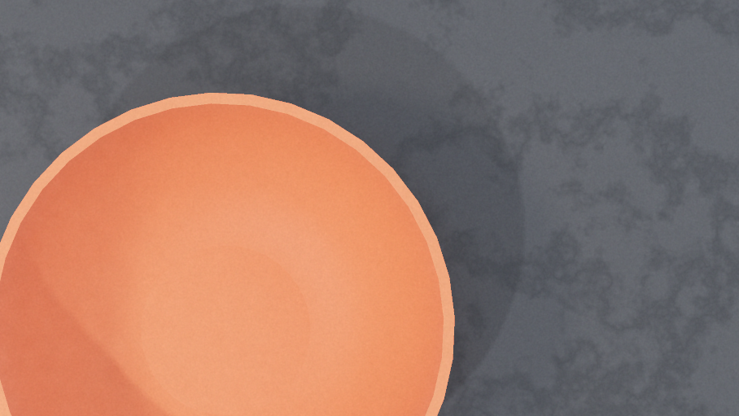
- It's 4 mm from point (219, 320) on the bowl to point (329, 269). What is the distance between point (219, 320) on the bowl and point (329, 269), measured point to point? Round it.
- 4 mm can't be right. It looks like about 4 cm.
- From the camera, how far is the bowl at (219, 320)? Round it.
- 61 cm
